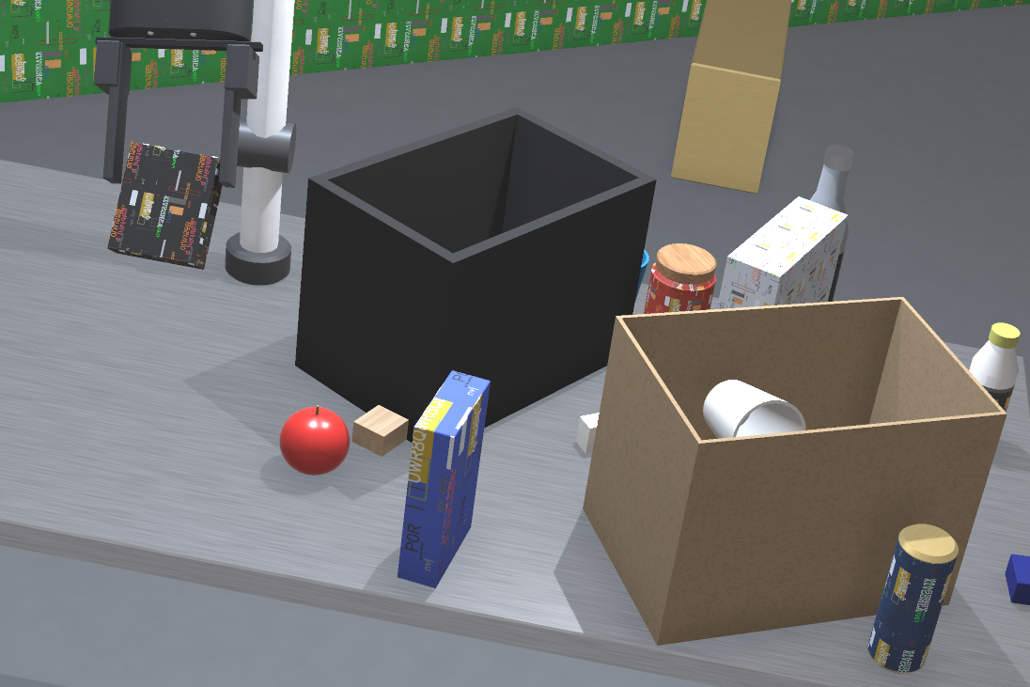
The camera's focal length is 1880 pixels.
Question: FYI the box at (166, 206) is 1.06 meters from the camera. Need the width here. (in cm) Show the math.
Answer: Distance from the camera ~ 106.0 cm, as given
Endpoints: (119, 194), (215, 216)
Apparent size = sqrt((215 - 119)**2 + (216 - 194)**2) = 98 px
Physical size = distance from the camera * apparent size / focal length = 106.0 * 98 / 1880 = 5.5 cm
